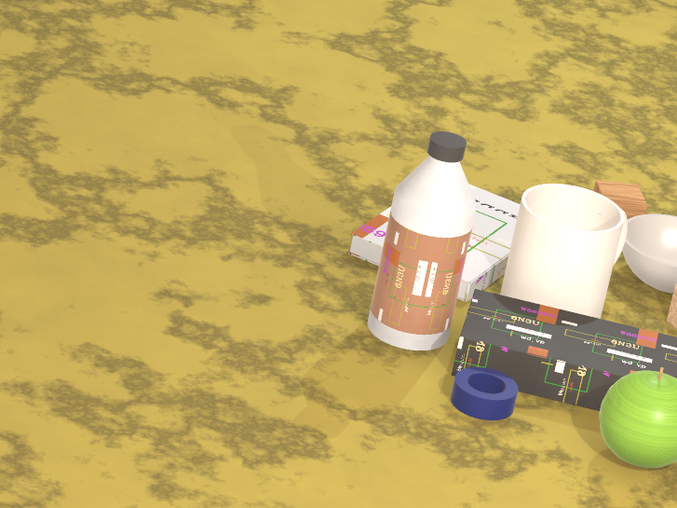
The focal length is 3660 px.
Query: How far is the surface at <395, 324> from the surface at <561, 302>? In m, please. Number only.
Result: 0.15
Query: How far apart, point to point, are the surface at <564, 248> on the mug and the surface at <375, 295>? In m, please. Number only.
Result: 0.16
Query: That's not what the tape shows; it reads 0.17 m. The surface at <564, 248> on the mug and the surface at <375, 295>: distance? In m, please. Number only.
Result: 0.17
